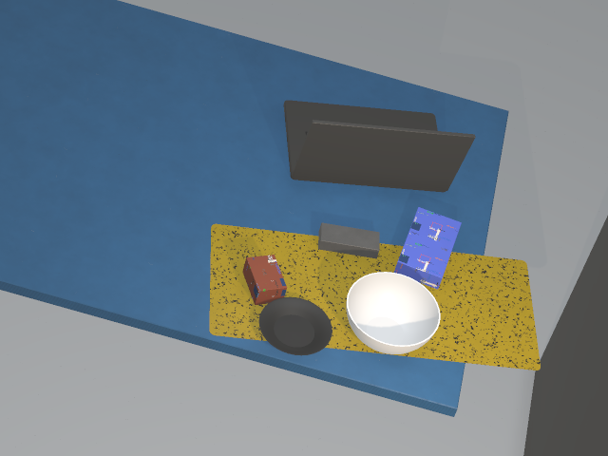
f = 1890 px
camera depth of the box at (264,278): 3.8 metres
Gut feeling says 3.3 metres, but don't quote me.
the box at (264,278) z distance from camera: 3.8 metres
